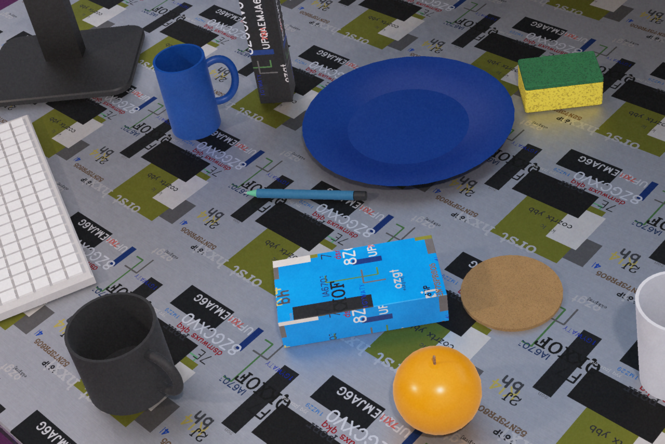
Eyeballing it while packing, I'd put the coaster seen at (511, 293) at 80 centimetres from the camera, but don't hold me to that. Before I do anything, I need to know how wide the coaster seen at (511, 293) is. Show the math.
Depth ≈ 106.5 cm
Endpoints: (460, 293), (562, 293)
Size in the image = 562 − 460 = 102 px
Focal length ≈ 1030 px
Actual size = depth × size in the image ÷ focal length = 106.5 × 102 ÷ 1030 = 10.5 cm
